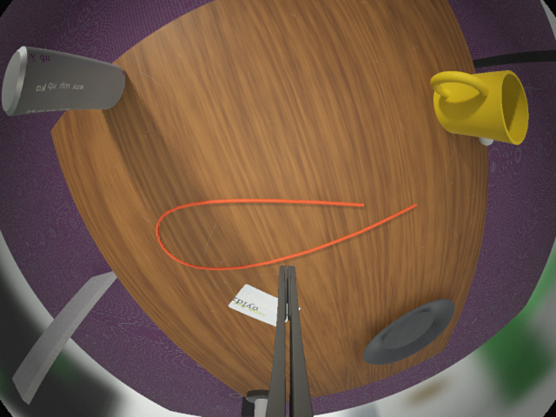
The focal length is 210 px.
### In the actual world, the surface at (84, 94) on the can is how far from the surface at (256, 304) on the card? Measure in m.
It comes to 0.311m.

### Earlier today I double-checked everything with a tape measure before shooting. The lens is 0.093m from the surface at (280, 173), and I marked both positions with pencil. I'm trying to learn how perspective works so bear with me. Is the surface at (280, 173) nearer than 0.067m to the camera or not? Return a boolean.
false

